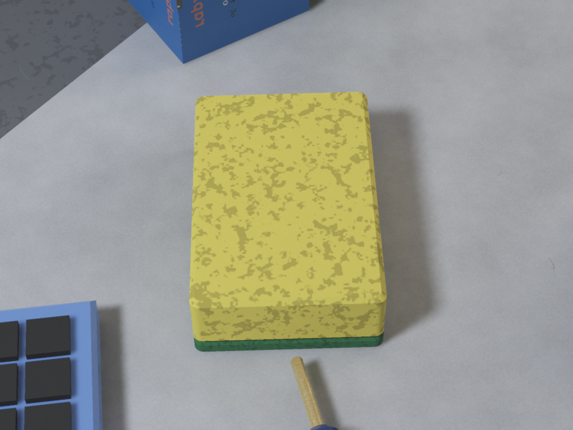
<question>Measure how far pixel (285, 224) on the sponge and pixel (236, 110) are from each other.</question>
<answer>6.5 centimeters or so.</answer>
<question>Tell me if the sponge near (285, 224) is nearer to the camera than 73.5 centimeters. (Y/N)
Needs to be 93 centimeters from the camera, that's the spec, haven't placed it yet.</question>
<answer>Y.</answer>
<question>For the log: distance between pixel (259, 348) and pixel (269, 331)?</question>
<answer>It's about 1.2 centimeters.</answer>
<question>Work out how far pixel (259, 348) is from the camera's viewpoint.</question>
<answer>About 46.4 centimeters from the camera.</answer>
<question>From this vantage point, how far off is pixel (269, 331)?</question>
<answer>Depth: 45.6 centimeters.</answer>
